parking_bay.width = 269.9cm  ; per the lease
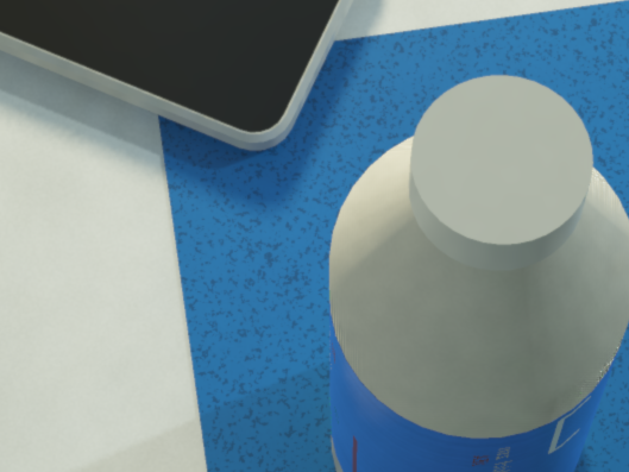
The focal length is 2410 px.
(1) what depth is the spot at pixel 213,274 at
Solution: about 57.2cm
